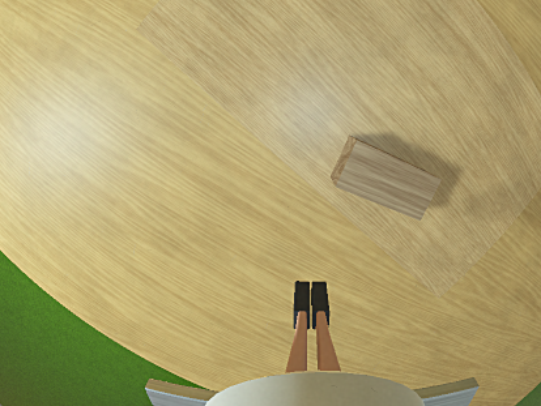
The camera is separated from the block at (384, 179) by 0.243 metres.
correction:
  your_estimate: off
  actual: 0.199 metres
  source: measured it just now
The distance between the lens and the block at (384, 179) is 0.199 metres.
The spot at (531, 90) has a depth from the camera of 0.188 metres.
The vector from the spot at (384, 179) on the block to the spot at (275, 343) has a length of 0.203 metres.
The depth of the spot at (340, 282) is 0.262 metres.
